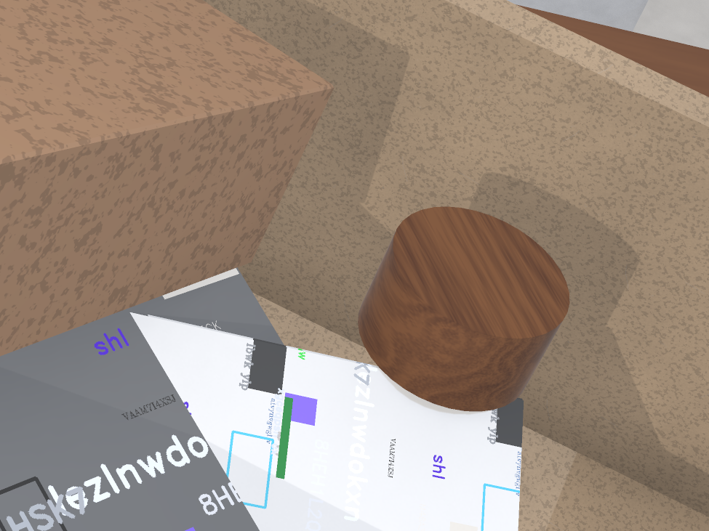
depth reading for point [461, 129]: 57.6cm.
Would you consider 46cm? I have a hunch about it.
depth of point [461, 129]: 57.6cm.
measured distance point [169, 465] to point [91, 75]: 10.7cm.
